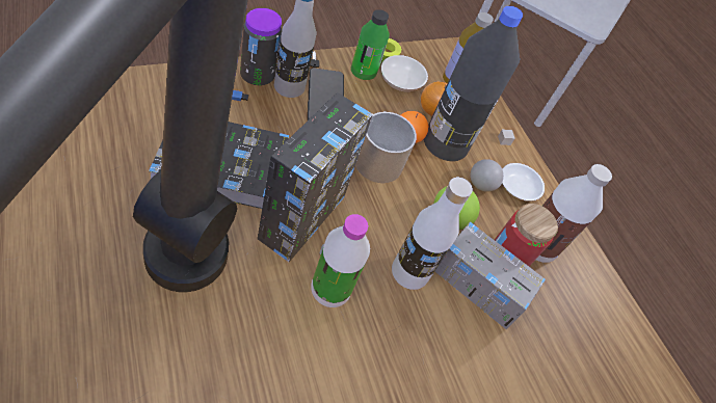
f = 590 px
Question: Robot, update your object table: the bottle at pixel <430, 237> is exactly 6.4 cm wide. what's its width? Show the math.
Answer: Actual size ~ 6.4 cm (your figure)
There's nothing to calculate: the width is 6.4 cm.
